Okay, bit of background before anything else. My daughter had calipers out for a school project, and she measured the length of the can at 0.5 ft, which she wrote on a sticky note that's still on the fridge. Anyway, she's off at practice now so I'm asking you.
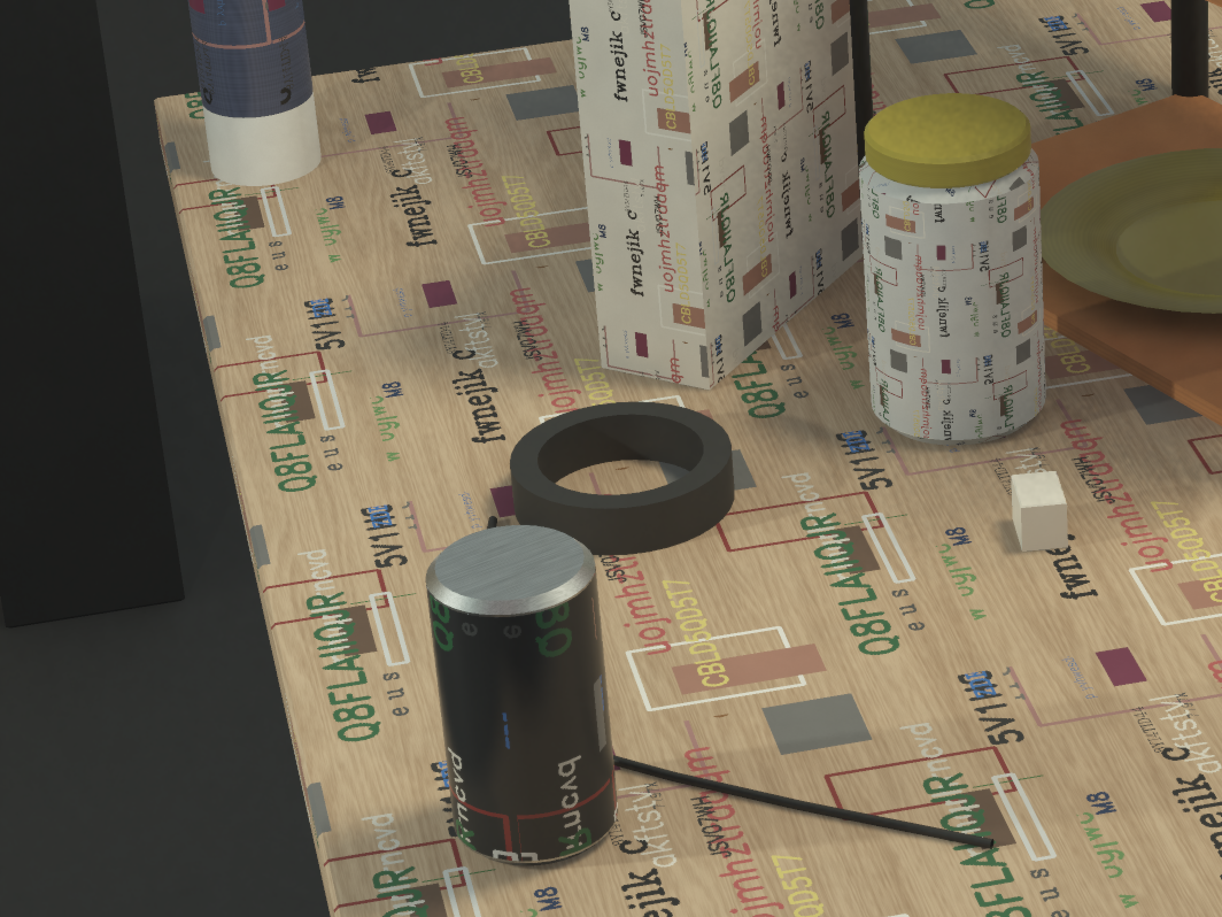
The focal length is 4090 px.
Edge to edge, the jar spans 0.3 ft.
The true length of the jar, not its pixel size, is 0.6 ft.
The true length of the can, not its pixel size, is 0.5 ft.
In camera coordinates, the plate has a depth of 7.7 ft.
